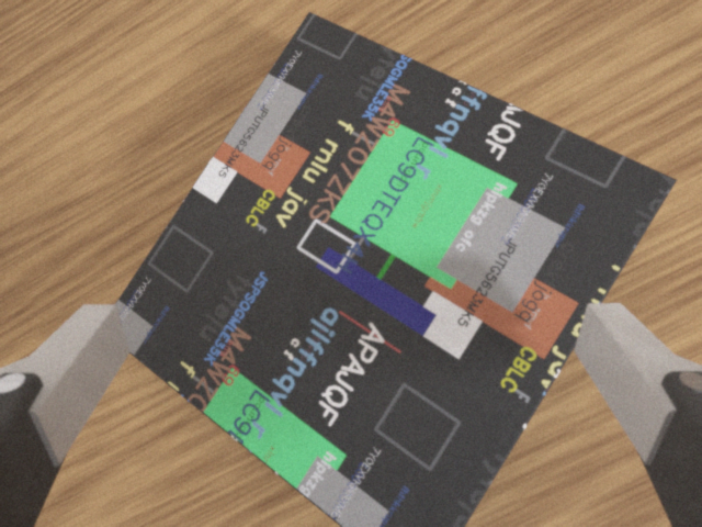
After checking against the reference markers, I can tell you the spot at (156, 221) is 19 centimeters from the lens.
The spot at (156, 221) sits 19 centimeters from the camera.
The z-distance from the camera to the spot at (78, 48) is 22 centimeters.
